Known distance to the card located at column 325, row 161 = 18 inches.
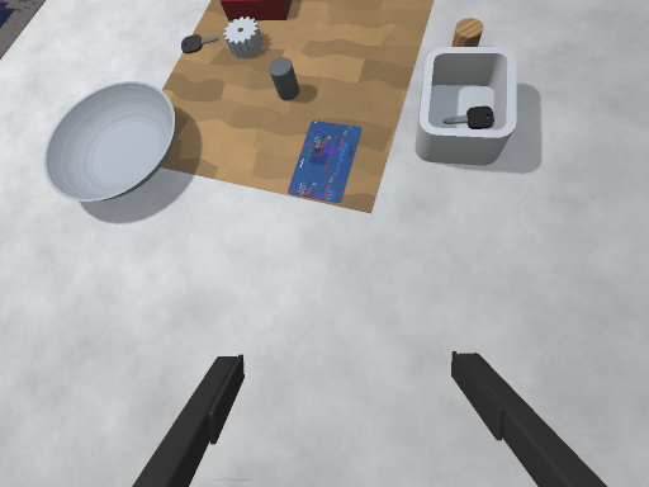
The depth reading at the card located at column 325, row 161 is 18 inches.
